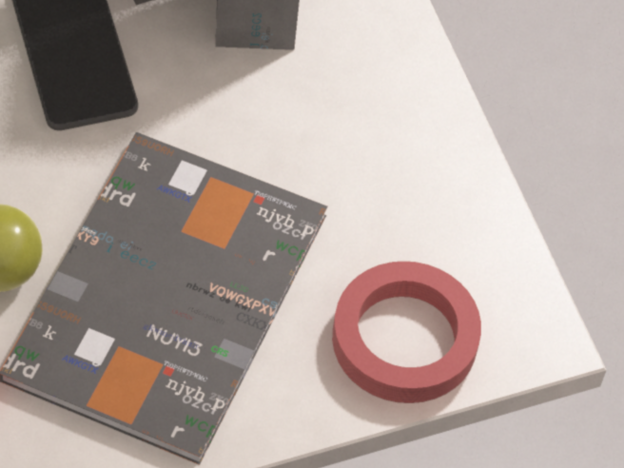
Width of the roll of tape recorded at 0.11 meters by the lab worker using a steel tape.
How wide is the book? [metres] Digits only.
0.17

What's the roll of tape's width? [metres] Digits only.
0.11

